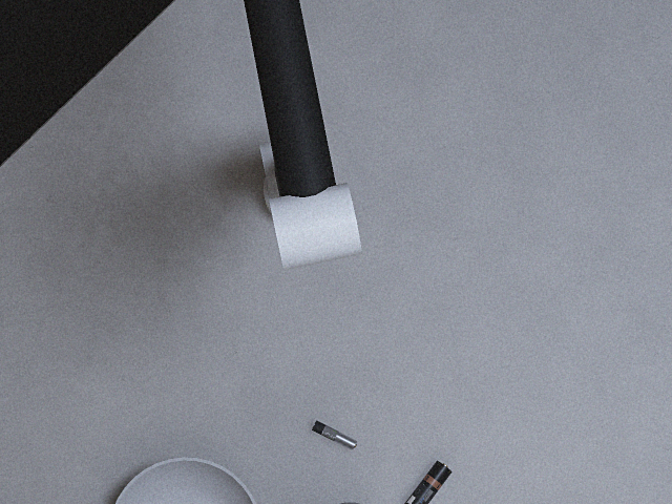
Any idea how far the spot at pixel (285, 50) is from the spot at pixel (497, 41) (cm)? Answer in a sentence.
They're about 53 cm apart.

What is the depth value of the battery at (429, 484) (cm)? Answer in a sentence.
I'd say 170 cm.

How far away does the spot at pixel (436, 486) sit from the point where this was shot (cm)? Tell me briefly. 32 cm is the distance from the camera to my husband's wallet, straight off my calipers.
170 cm.

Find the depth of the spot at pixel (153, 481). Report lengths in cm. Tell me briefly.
170 cm from the camera.

